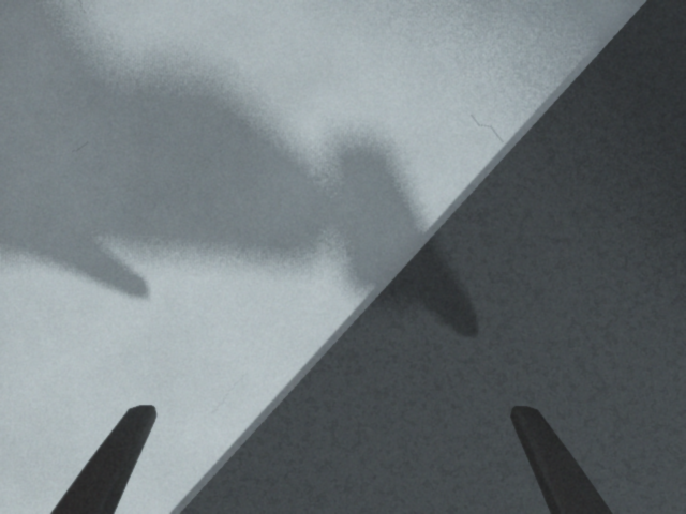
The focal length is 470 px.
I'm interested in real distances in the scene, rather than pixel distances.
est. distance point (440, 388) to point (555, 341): 4 centimeters
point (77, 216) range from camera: 16.8 centimeters
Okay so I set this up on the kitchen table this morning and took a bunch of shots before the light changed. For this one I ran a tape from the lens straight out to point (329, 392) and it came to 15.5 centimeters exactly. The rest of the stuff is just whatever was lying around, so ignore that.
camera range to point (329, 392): 15.5 centimeters
